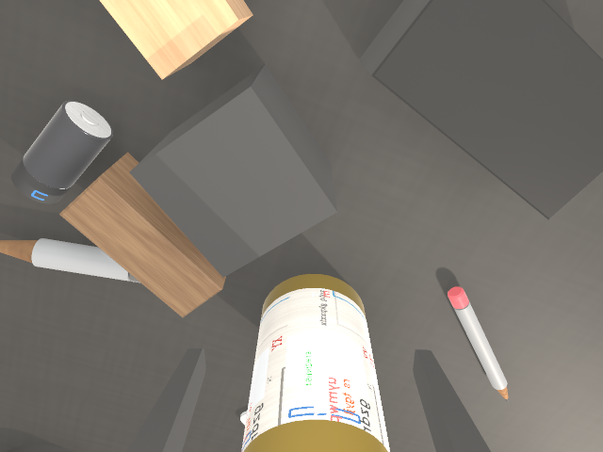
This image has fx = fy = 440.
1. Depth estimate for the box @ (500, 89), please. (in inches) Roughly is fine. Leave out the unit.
7
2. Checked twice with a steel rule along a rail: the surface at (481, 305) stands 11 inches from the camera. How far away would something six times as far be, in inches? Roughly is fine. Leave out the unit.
66
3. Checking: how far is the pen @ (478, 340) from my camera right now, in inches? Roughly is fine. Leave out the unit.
11
